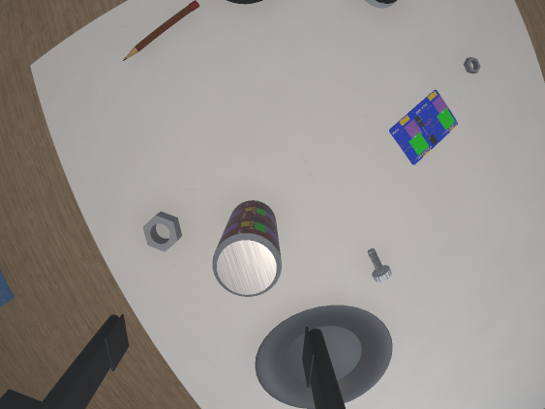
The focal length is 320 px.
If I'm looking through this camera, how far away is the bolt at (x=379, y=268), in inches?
Around 14.4 inches
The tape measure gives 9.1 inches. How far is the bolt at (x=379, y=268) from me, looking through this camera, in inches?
9.1 inches
